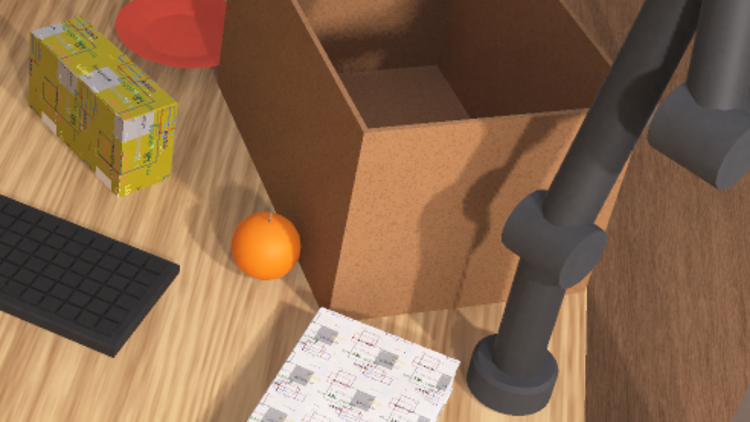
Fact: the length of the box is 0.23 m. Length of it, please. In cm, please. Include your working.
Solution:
True size = 23.0 cm (from the question)
No estimate is needed, so the answer is 23.0 cm.
